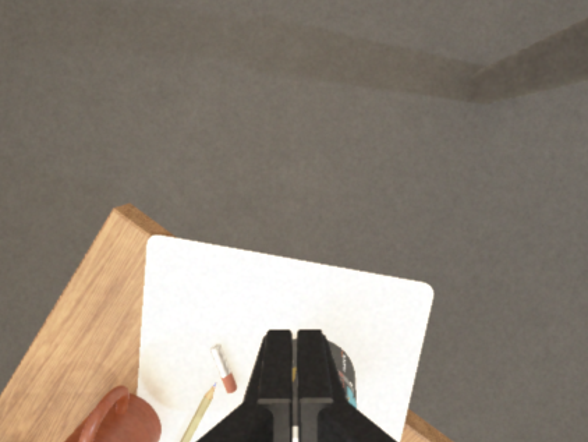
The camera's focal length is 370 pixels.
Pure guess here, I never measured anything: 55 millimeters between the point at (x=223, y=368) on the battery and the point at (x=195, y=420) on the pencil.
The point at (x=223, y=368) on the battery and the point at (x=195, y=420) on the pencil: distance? Approximately 63 millimeters.
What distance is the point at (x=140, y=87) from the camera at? 1055 millimeters from the camera.
